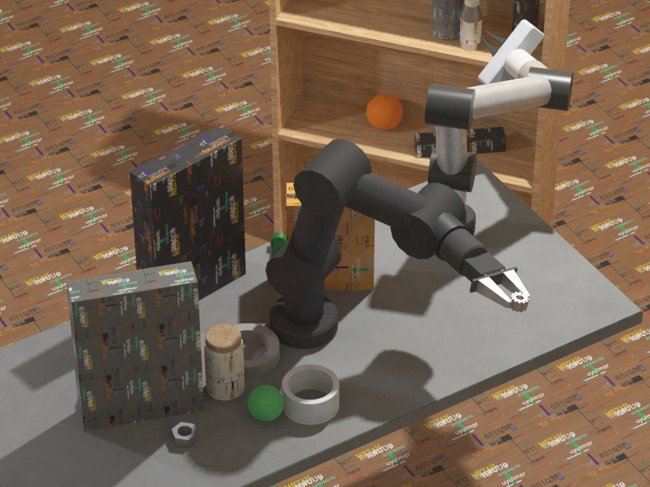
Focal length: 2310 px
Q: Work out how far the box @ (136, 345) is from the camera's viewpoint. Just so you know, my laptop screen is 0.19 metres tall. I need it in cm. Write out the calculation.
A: Physical size ≈ 20.7 cm
Opposite edges: (73, 352), (200, 340)
Apparent size = √((200 − 73)² + (352 − 340)²) = 128 px
Distance from the camera = focal length × physical size / apparent size = 2310 × 20.7 / 128 = 373.6 cm
